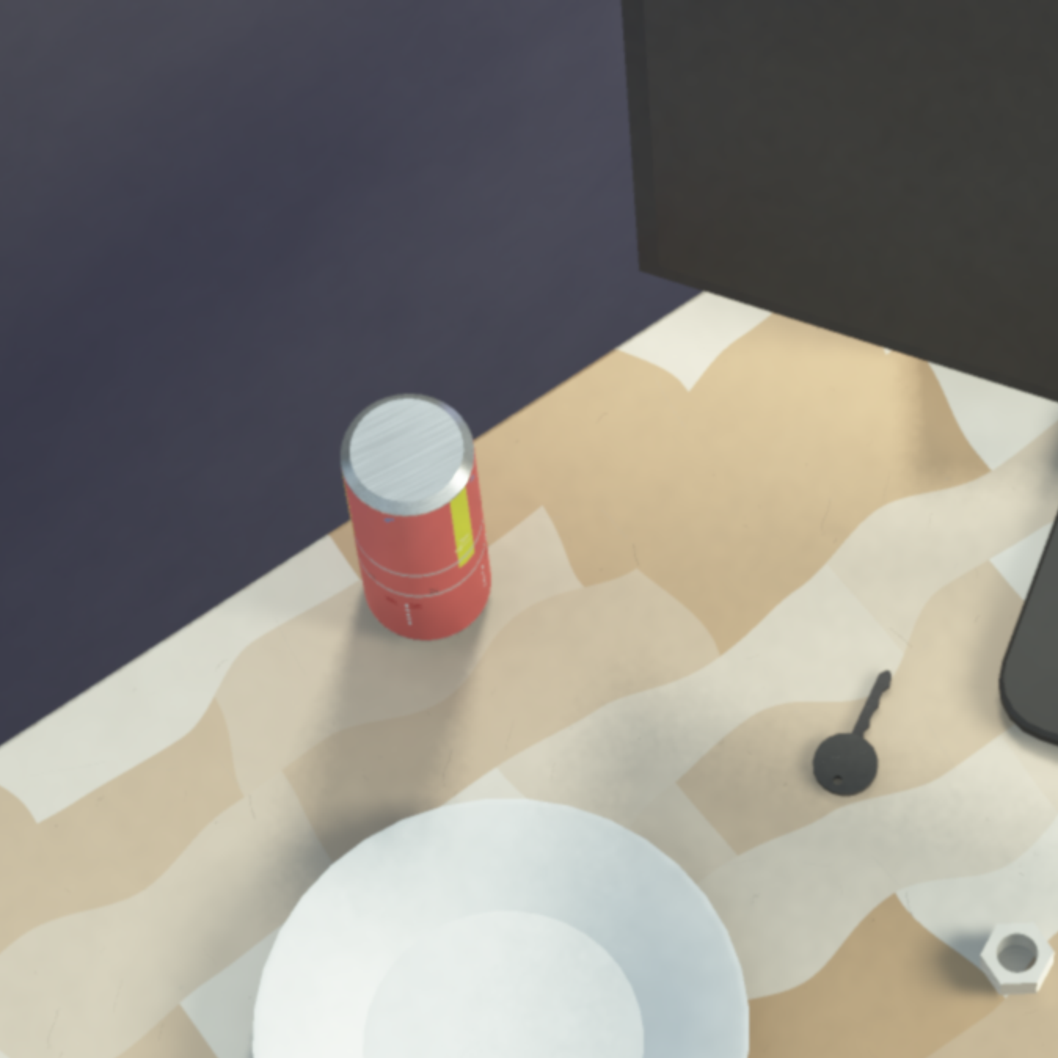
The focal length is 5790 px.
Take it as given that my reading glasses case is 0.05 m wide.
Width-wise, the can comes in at 0.05 m.
